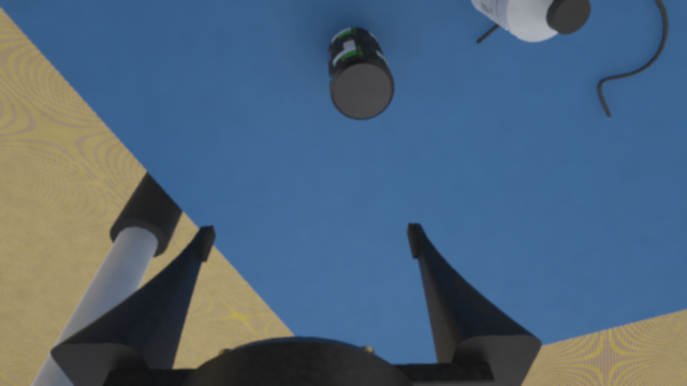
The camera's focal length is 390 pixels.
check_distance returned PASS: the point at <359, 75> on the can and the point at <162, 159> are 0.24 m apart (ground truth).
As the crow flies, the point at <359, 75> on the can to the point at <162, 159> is 0.24 m.
